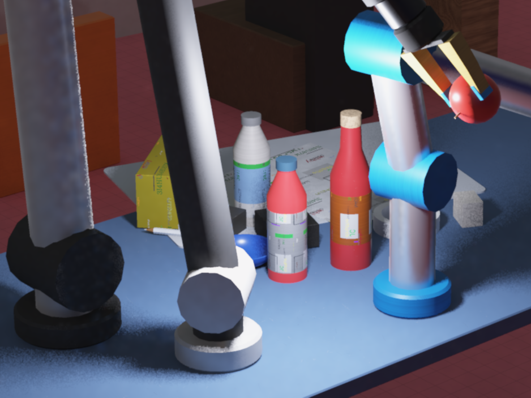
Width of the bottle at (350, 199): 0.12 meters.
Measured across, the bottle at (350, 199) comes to 0.12 meters.
